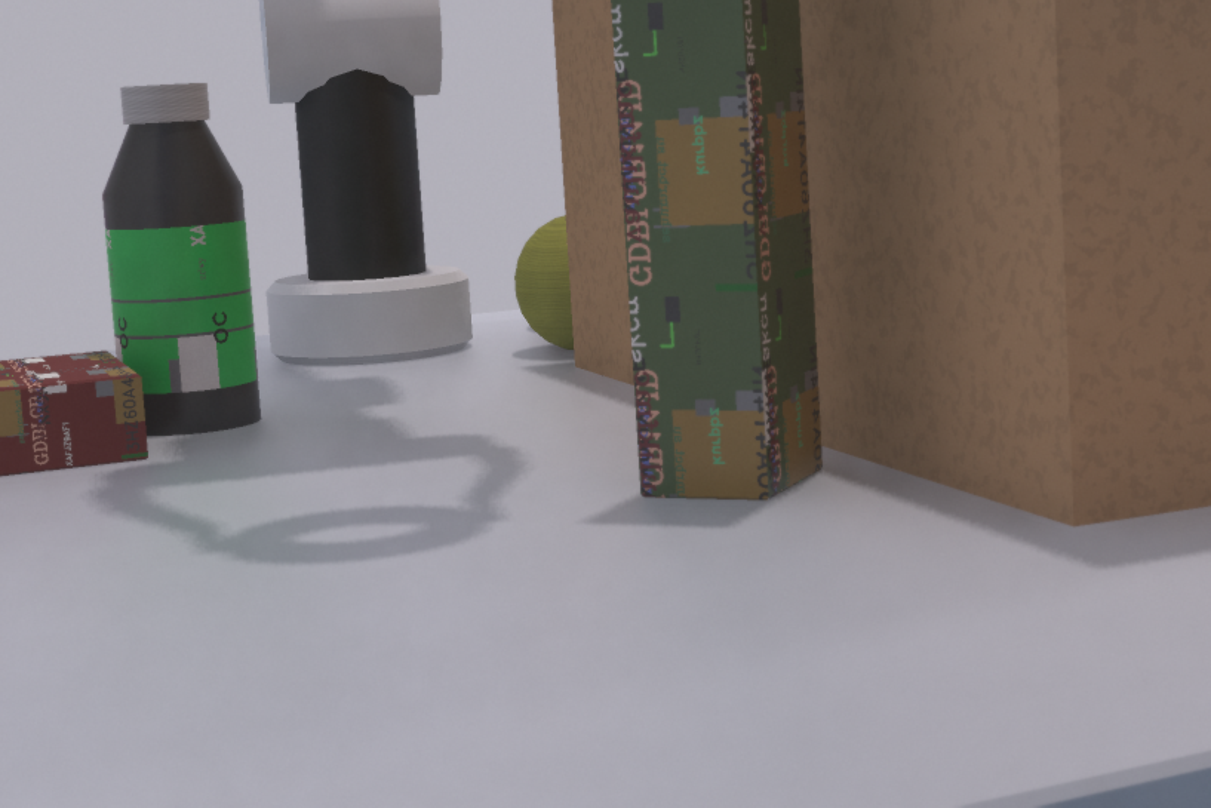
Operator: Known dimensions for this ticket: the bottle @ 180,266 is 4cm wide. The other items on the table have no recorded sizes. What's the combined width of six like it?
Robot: 24cm
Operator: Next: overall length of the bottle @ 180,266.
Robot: 10.3cm
